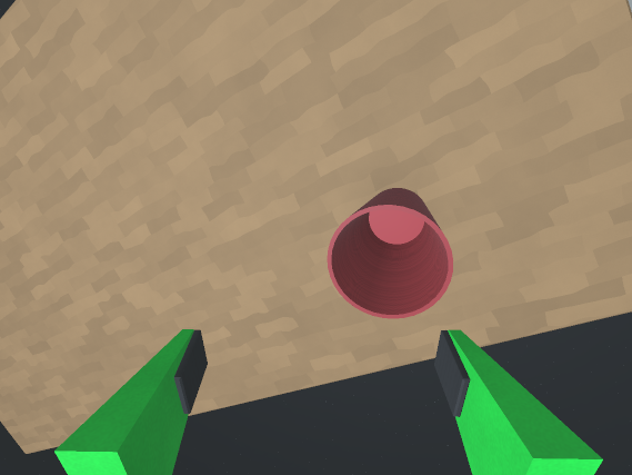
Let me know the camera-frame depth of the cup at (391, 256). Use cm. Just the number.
32.1

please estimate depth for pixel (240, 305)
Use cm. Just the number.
41.8

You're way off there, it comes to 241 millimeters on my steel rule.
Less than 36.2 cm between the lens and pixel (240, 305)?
Yep.

